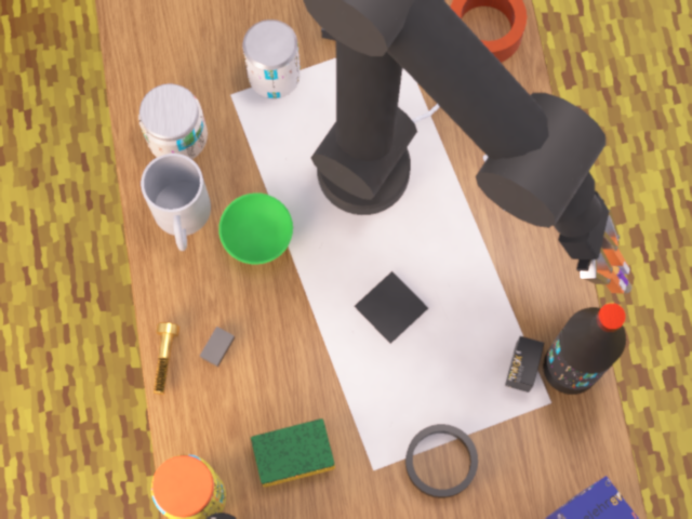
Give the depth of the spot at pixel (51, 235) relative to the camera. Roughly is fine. Roughly 278 cm.
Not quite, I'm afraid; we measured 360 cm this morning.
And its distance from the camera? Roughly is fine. 360 cm.
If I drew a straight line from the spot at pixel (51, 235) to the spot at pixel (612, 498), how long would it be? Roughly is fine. Roughly 199 cm.
